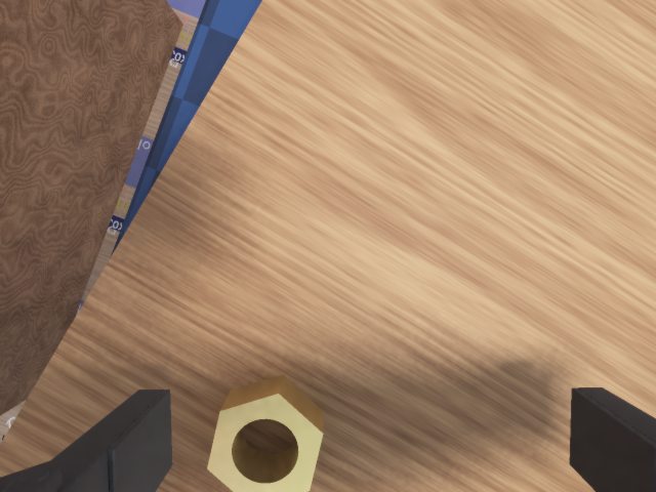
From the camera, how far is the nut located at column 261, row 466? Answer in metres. 0.15 m
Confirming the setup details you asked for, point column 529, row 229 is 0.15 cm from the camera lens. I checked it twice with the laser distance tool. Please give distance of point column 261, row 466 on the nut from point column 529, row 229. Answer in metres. 0.118 m
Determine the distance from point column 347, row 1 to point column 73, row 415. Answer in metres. 0.165 m
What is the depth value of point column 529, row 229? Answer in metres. Roughly 0.155 m. The 0.15 cm figure must have the wrong number or unit.
